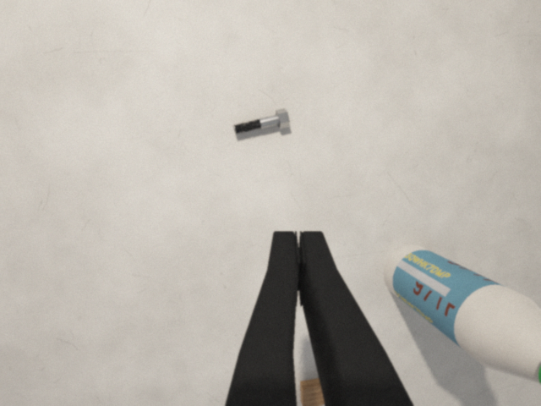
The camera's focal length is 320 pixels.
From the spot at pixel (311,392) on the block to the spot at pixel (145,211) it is 8.5 inches.
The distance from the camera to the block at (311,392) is 11.3 inches.
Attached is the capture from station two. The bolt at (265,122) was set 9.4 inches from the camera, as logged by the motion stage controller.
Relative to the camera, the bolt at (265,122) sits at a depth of 9.4 inches.
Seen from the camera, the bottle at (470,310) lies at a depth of 7.8 inches.
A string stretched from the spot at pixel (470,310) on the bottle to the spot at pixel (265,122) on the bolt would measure 7.3 inches.
